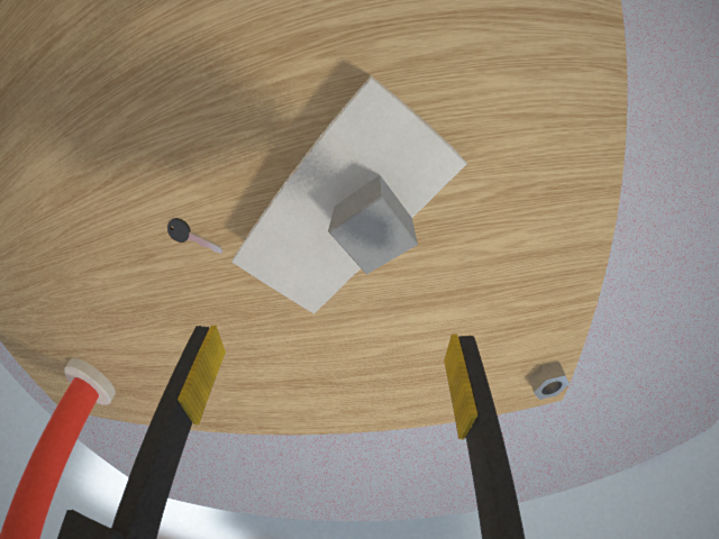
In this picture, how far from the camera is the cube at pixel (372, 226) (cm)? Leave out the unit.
15.5
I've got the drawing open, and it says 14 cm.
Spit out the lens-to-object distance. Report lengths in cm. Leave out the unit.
14
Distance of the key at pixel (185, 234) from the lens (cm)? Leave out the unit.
21.3
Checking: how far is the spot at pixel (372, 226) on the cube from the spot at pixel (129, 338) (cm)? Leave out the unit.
29.8
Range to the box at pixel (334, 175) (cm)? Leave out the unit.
15.6
